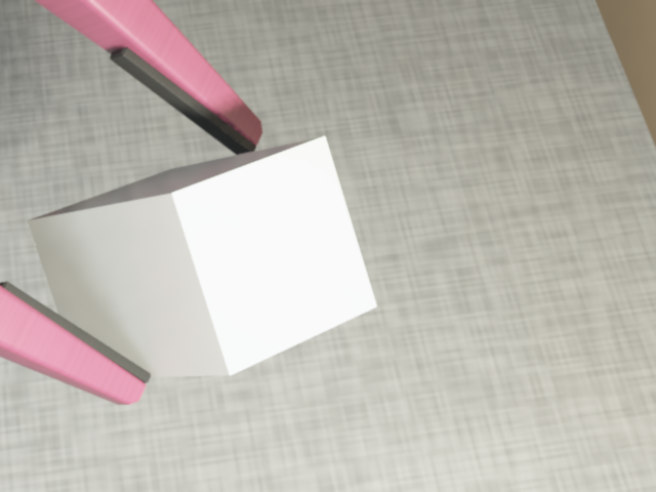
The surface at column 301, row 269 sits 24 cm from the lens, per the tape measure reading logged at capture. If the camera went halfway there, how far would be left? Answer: That would be 12 cm.
